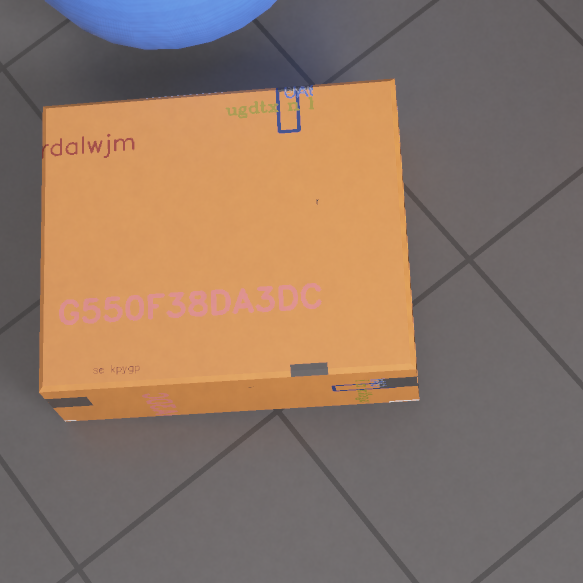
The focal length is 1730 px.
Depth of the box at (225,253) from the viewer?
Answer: About 11.2 in.
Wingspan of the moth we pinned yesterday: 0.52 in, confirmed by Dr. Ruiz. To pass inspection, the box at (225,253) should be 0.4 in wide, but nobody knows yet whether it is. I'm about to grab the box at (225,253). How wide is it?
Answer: About 2.4 in.
